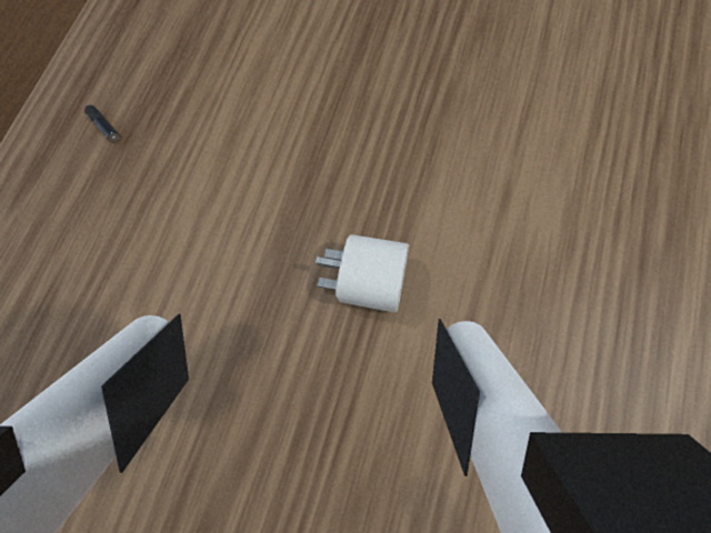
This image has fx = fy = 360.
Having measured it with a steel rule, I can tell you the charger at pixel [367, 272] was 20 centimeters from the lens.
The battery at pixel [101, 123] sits 28.1 centimeters from the camera.
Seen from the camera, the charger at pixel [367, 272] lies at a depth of 20 centimeters.
